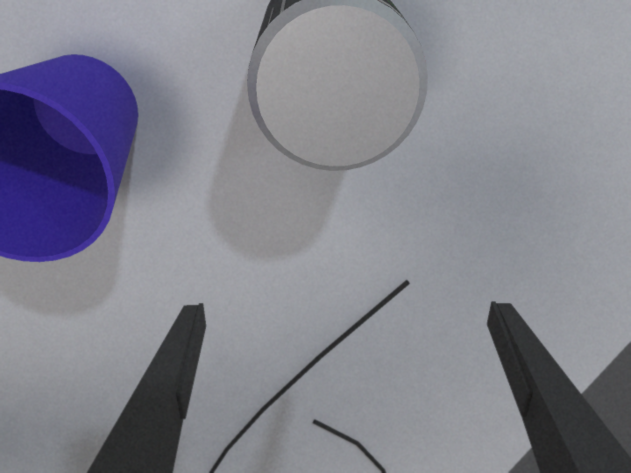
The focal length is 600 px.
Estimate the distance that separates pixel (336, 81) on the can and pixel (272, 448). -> 36.8 cm
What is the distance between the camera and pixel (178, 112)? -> 36 cm
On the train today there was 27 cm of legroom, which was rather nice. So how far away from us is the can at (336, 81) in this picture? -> 24 cm
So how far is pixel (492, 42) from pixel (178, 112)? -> 18.8 cm
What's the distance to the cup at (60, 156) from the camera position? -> 35.8 cm
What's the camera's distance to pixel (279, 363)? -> 46.3 cm
